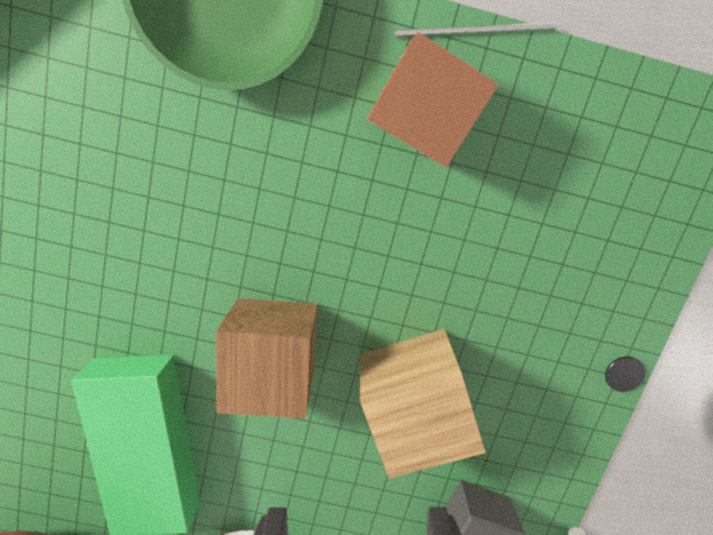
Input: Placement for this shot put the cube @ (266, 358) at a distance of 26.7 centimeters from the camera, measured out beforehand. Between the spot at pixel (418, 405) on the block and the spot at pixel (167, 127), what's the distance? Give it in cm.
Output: 20.5
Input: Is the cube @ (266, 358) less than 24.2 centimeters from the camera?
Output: No.
